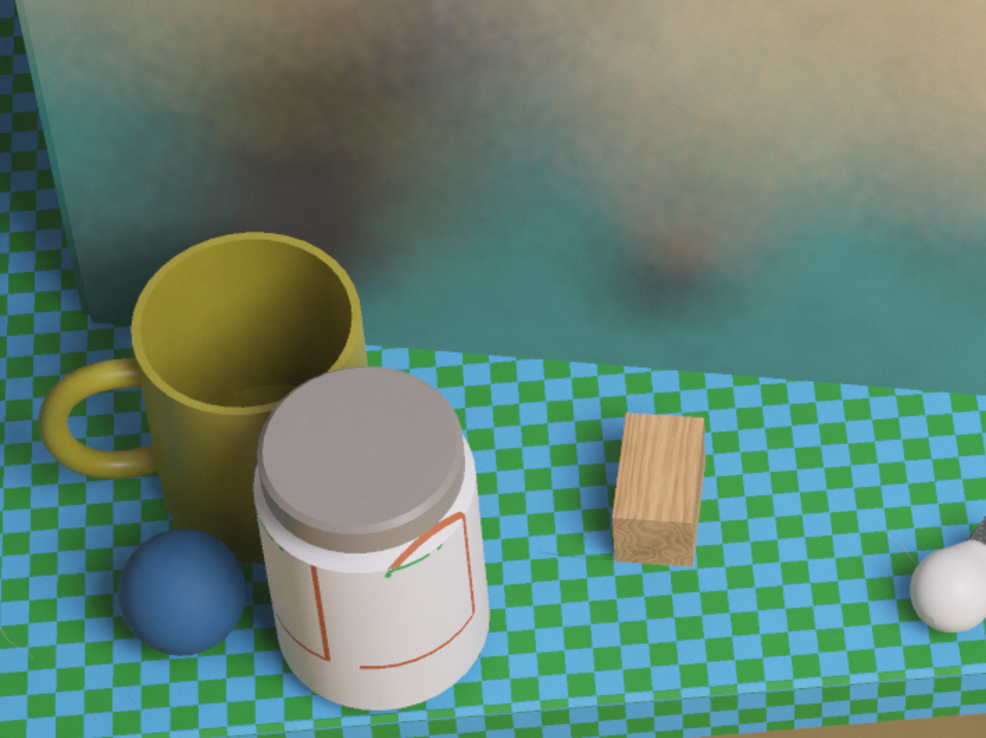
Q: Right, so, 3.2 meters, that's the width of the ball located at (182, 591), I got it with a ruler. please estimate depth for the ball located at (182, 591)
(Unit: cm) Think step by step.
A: 3.2 meters can't be right, so I'll go by the picture.
Physical size ≈ 4.2 cm
Edge pixels: (137, 636), (226, 547)
Size in pixels = sqrt((226 - 137)^2 + (636 - 547)^2) = 126 px
Focal length ≈ 4270 px
Depth = focal length * physical size / size in pixels = 4270 * 4.2 / 126 = 142.3 cm
